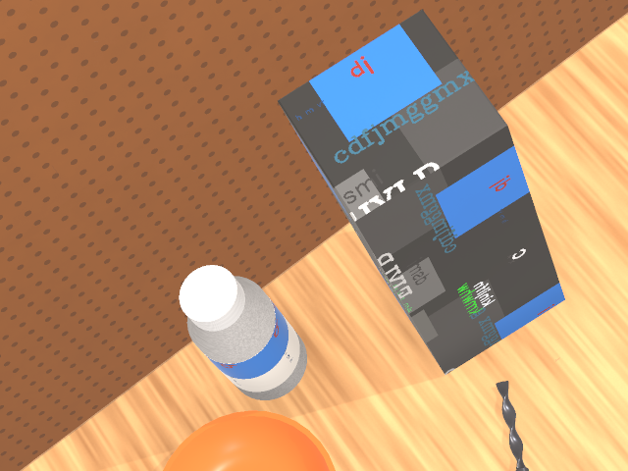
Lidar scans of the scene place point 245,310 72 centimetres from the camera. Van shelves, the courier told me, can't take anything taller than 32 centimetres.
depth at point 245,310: 72 centimetres
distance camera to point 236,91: 115 centimetres
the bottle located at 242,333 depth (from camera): 72 centimetres
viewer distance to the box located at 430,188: 61 centimetres
